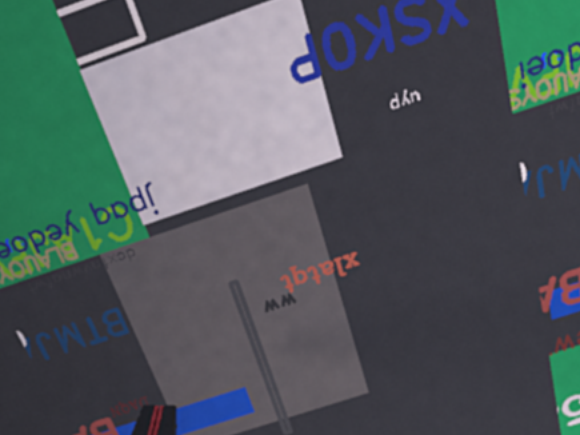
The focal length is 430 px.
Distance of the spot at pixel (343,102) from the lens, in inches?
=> It's roughly 6.4 inches from the lens.
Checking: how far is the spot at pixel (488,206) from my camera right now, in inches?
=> Close to 7.1 inches.
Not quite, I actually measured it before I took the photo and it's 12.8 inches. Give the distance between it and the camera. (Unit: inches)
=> 12.8 inches from the camera.
